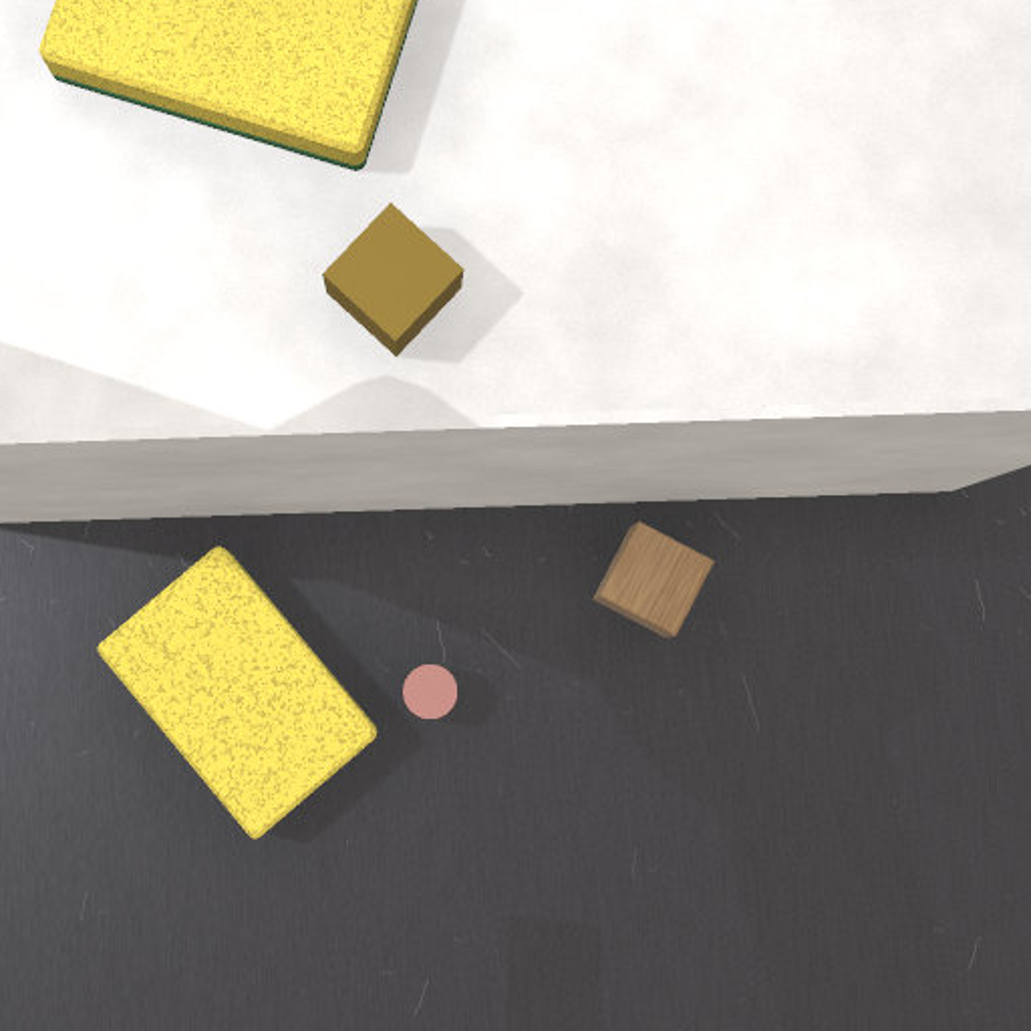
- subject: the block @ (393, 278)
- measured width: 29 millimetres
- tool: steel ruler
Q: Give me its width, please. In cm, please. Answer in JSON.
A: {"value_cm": 2.9}
